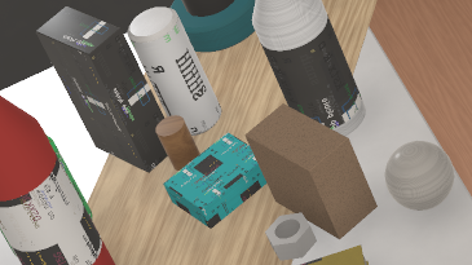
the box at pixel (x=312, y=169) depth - 178 centimetres.
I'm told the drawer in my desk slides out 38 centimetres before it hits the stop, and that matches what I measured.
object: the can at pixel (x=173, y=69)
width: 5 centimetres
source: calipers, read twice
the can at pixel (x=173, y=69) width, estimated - 5 centimetres.
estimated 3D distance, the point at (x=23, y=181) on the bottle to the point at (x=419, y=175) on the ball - 35 centimetres.
